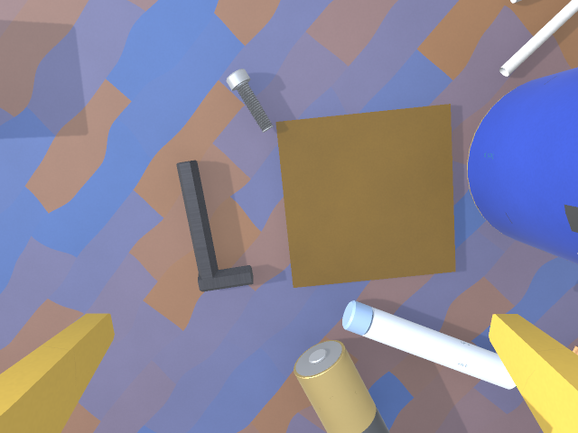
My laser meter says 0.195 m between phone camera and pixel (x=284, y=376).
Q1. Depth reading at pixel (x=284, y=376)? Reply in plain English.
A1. Pixel (x=284, y=376) sits 0.195 m from the camera.

